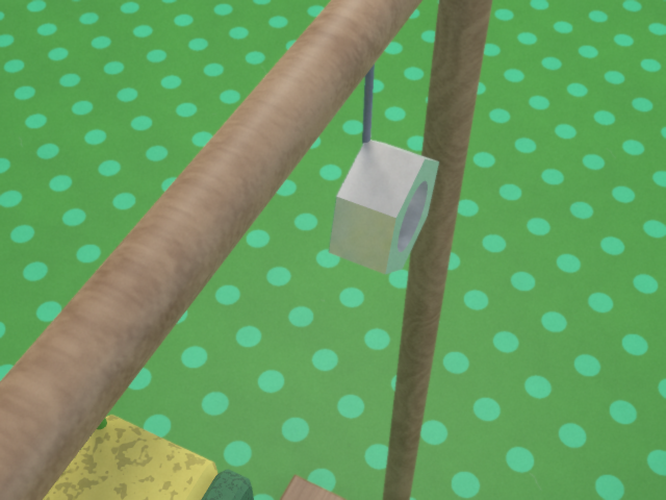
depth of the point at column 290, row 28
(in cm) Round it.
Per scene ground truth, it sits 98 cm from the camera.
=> 98 cm
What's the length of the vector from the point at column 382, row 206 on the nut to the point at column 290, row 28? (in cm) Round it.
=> 78 cm
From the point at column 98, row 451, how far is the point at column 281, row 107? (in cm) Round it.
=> 7 cm
